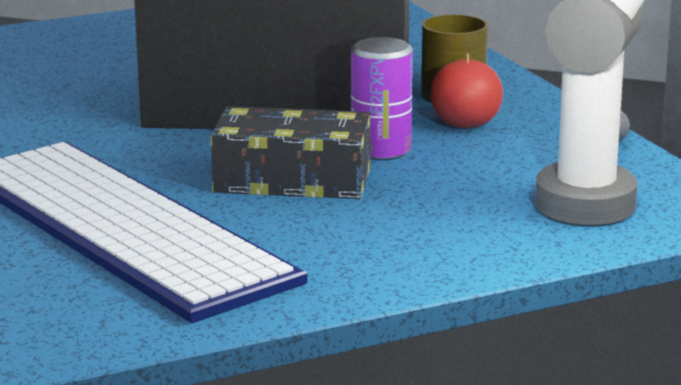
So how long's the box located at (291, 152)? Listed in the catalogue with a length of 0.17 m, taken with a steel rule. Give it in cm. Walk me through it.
Actual size = 17.0 cm, as given
Answer: 17.0 cm
